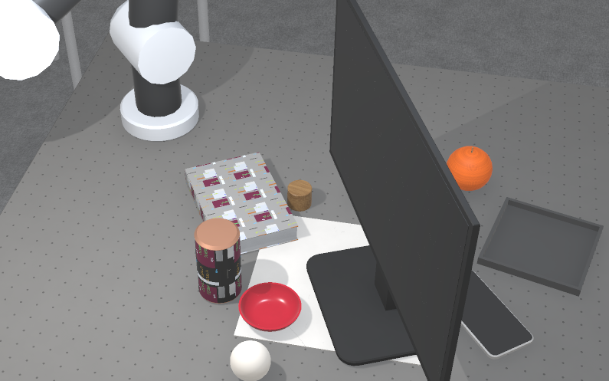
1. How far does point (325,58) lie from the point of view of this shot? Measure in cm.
196 centimetres
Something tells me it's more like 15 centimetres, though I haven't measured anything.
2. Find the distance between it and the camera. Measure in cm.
196 centimetres
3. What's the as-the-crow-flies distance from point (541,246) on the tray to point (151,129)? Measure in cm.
69 centimetres
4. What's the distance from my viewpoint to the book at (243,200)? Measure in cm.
160 centimetres
